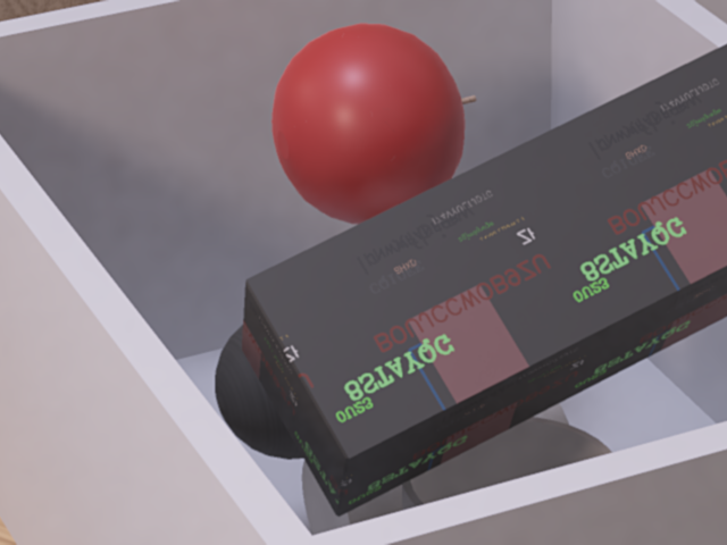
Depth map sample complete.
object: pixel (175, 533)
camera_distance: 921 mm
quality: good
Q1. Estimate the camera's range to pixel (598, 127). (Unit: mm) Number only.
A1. 988

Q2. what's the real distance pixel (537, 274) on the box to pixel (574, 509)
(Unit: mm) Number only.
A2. 130

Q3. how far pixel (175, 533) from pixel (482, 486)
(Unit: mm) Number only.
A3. 166

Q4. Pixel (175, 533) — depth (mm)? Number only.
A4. 921

